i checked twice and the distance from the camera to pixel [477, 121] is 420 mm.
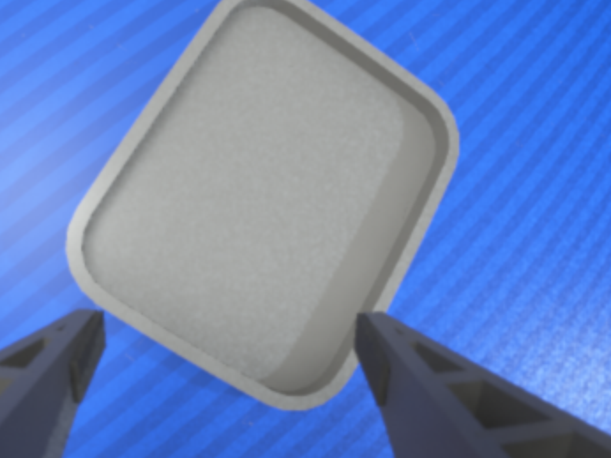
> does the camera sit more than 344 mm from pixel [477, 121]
Yes.
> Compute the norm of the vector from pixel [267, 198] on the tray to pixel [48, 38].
170 mm.
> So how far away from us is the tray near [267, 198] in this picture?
356 mm.
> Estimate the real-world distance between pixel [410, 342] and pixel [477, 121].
309 mm.
